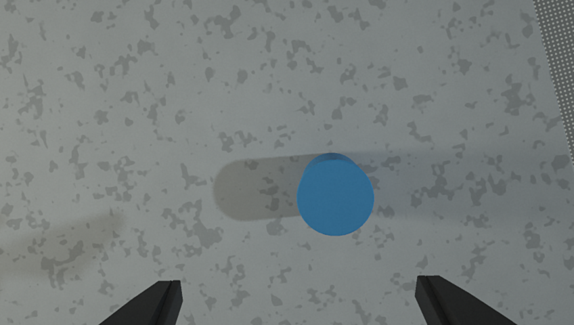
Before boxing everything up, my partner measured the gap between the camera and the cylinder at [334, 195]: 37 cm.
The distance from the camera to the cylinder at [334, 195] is 37 cm.
